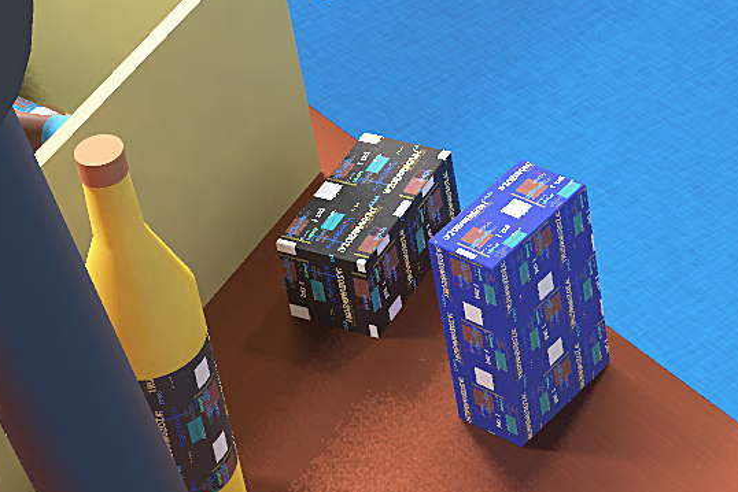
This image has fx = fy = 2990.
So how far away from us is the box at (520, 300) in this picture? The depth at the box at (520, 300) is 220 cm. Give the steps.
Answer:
Distance from the camera: about 220.0 cm, as given
Answer: 220.0 cm
